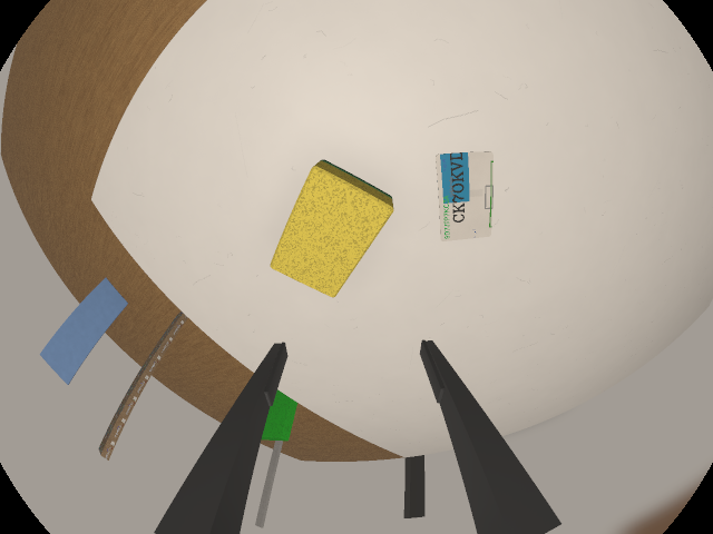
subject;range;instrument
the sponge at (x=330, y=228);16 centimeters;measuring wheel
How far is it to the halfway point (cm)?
8 centimeters
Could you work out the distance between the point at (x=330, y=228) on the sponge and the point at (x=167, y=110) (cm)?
16.9 centimeters
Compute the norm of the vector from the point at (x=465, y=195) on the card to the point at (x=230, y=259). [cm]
20.3 centimeters
